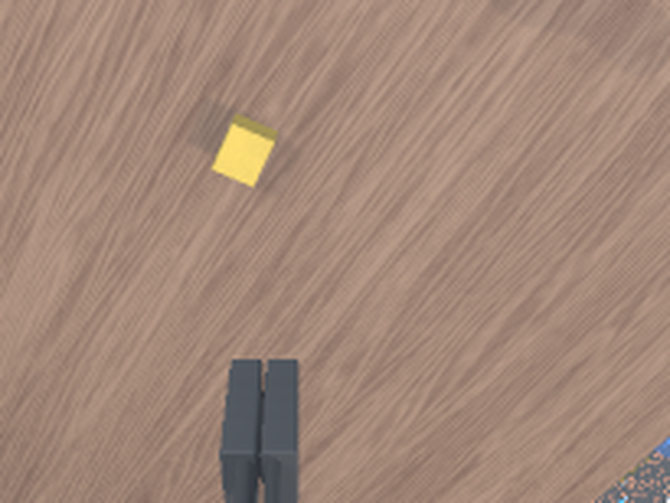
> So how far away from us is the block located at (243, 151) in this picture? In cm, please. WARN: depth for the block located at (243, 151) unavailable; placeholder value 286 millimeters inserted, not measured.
40.1 centimetres
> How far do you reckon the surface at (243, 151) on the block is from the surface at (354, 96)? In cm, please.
6.5 centimetres
